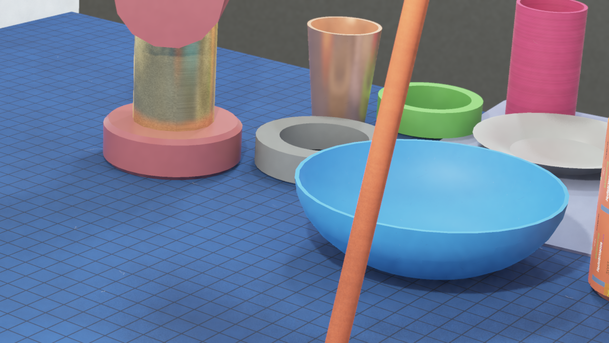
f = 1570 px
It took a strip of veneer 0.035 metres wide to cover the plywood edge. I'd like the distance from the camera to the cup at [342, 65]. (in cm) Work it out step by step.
Physical size ≈ 5.8 cm
Edge pixels: (309, 63), (373, 72)
Size in the image = √((373 - 309)² + (72 - 63)²) = 65 px
Distance from the camera = focal length × physical size / size in the image = 1570 × 5.8 / 65 = 140.1 cm
